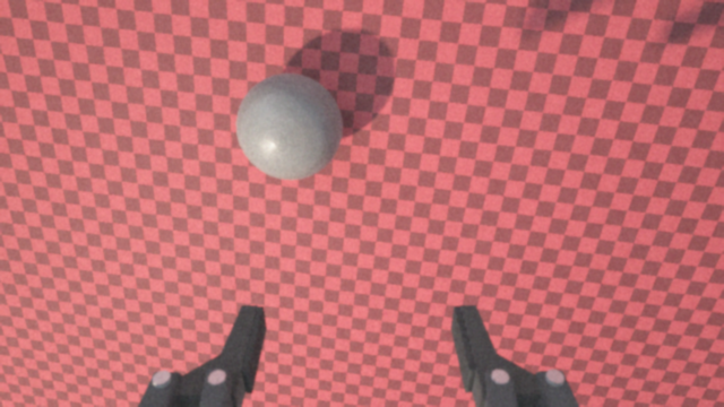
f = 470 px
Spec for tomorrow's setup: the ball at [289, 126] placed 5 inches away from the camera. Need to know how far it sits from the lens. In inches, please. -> 8.9
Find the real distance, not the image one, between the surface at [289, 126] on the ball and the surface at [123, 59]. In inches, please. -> 4.9
